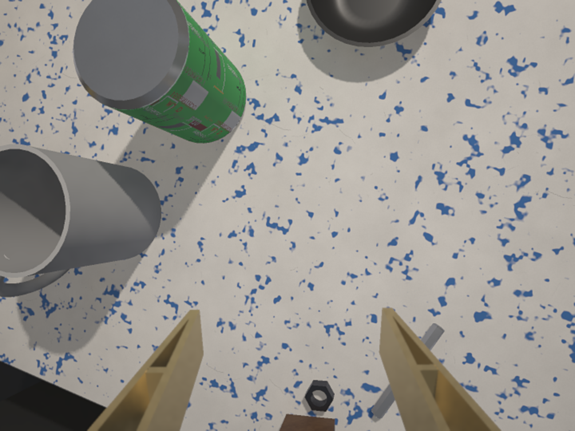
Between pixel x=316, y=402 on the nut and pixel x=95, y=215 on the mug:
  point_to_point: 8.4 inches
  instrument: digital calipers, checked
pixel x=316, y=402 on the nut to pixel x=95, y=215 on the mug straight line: 8.4 inches.
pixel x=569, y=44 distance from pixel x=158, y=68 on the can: 10.9 inches.
